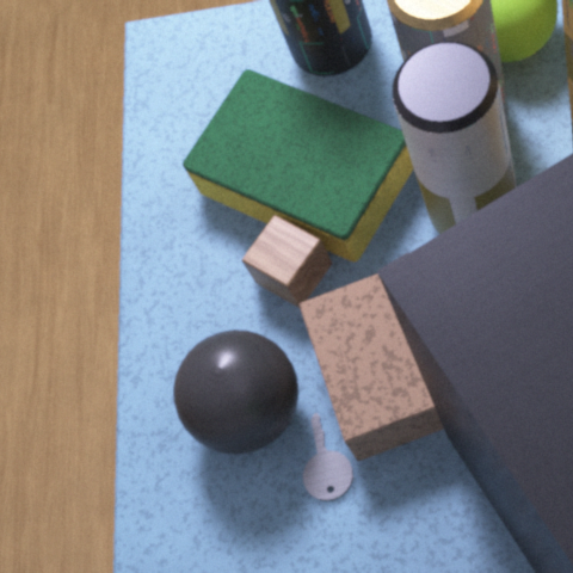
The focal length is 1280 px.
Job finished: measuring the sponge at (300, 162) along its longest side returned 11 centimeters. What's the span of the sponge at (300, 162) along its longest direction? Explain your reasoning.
Actual size ≈ 11.0 cm (as stated)
So the length is 11.0 cm.
